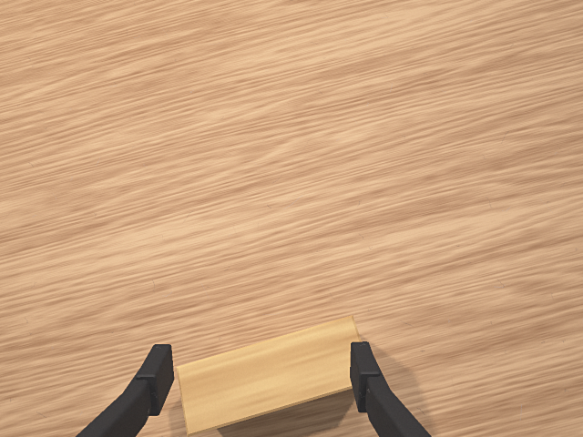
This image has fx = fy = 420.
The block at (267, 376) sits 0.21 metres from the camera.
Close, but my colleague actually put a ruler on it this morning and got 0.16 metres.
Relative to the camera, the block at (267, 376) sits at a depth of 0.16 metres.
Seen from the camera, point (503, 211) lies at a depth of 0.22 metres.
